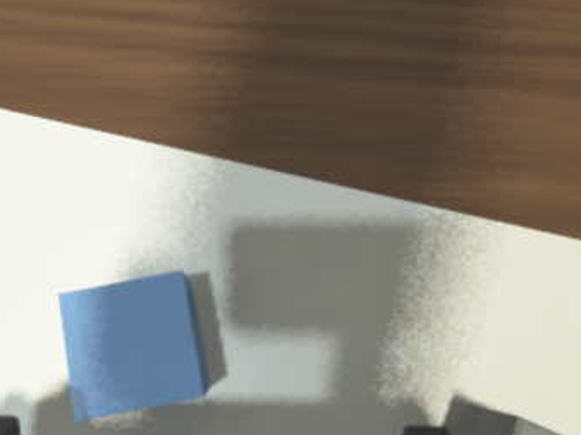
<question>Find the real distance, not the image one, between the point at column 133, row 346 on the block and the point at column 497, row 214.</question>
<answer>Approximately 12.5 cm</answer>
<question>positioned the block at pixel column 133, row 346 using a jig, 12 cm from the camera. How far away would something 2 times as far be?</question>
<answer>24 cm</answer>
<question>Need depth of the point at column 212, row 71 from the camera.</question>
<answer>Approximately 17.6 cm</answer>
